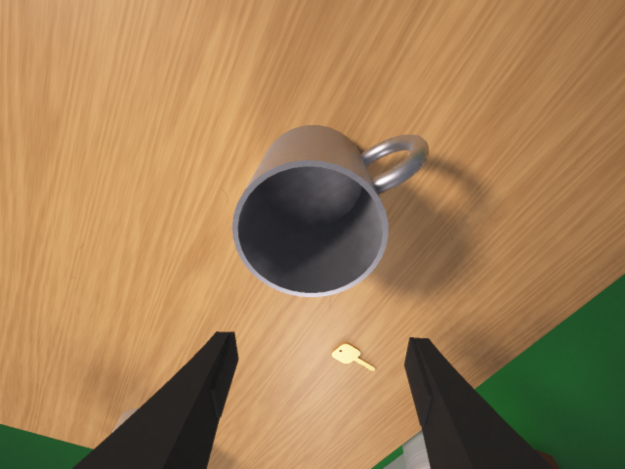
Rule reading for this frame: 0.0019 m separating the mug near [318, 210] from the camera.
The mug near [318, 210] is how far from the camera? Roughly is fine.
About 0.26 m, going by the photo. Is 0.0019 m a typo?
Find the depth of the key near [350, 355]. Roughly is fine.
0.34 m
